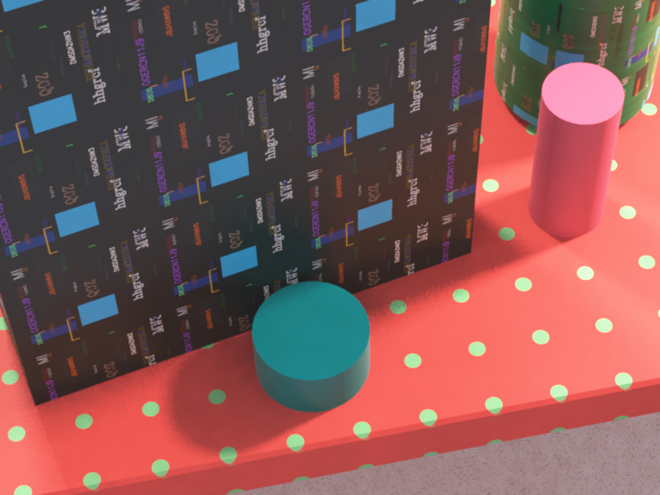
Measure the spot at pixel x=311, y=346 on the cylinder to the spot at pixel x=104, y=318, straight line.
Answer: 3.6 inches
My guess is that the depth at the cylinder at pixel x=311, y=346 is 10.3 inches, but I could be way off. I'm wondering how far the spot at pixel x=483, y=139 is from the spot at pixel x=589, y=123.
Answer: 4.3 inches
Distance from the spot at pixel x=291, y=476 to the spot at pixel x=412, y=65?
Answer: 7.9 inches
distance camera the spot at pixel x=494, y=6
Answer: 35.5 inches
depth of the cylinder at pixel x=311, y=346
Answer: 29.4 inches
